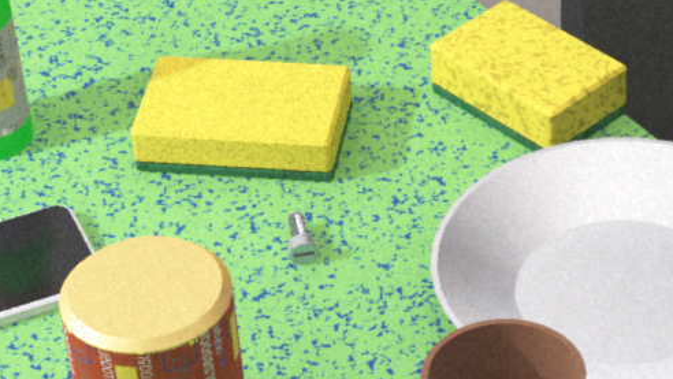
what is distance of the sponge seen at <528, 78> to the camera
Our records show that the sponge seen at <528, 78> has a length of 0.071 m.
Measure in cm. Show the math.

Real span = 7.1 cm (given)
Opposite edges: (447, 35), (606, 123)
Span in the image = √((606 − 447)² + (123 − 35)²) = 182 px
Focal length ≈ 2450 px
Distance from the camera = focal length × real span ÷ span in the image = 2450 × 7.1 ÷ 182 = 95.6 cm
